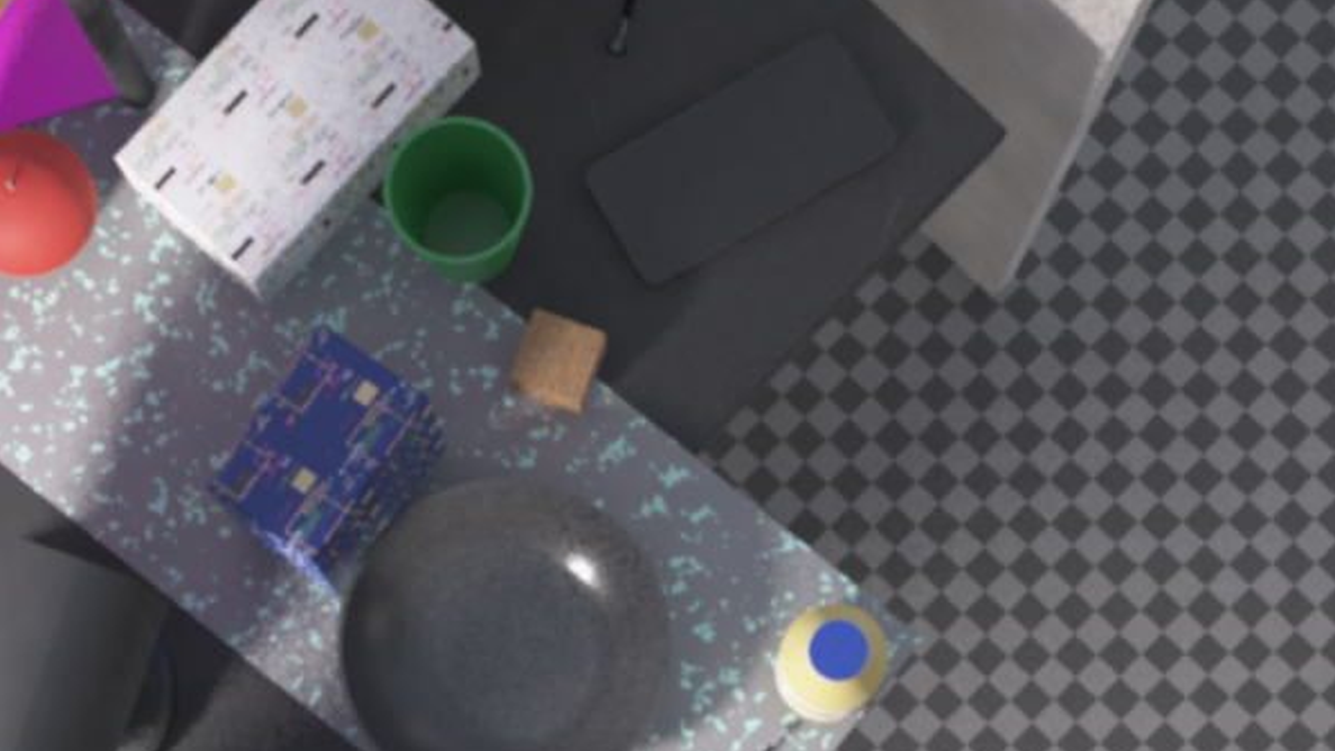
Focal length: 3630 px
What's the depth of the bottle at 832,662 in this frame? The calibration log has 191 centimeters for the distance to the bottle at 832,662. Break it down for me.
Distance from the camera ≈ 191.0 cm (given)
Answer: 191.0 cm
